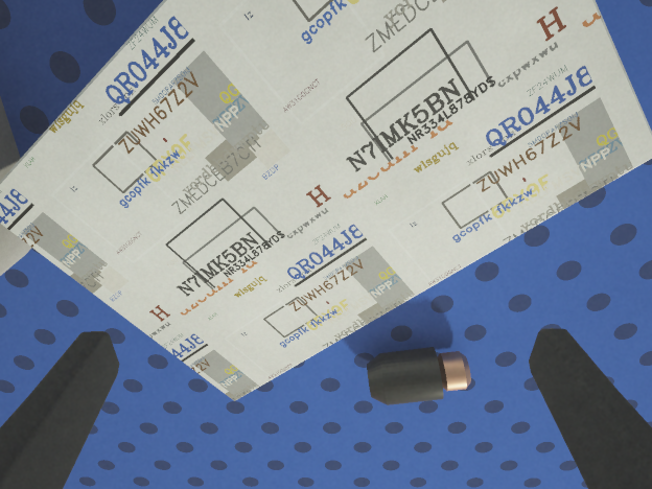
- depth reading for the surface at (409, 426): 24 cm.
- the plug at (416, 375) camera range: 19 cm.
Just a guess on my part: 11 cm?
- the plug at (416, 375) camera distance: 19 cm.
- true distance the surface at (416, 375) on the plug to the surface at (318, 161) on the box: 11 cm.
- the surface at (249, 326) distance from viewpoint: 17 cm.
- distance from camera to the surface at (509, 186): 13 cm.
